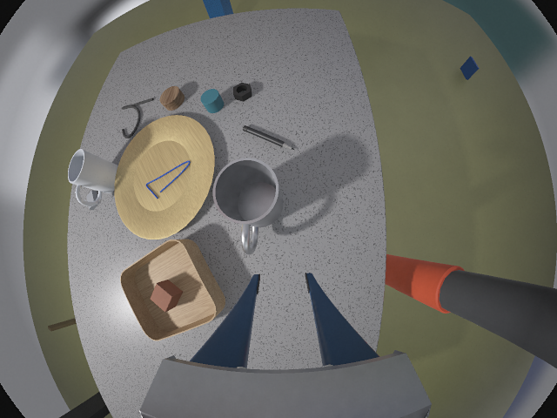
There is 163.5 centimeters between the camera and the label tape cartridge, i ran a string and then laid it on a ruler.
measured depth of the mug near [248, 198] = 31.4 centimeters
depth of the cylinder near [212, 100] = 31.1 centimeters
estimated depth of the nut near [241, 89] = 34 centimeters
